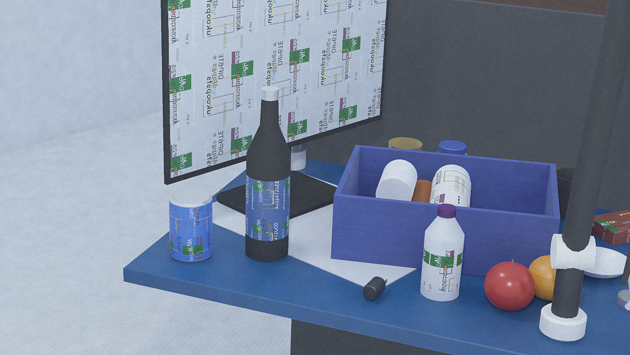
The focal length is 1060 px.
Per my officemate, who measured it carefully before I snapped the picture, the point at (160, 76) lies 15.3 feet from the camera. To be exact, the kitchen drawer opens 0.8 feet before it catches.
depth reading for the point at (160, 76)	15.3 feet
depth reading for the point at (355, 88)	6.7 feet
